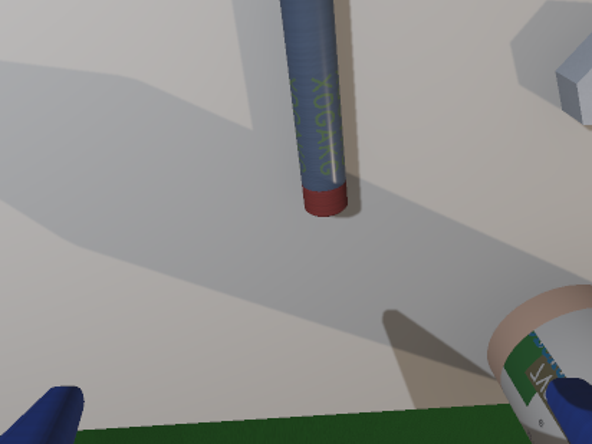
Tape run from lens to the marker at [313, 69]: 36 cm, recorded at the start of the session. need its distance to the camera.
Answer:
36 cm
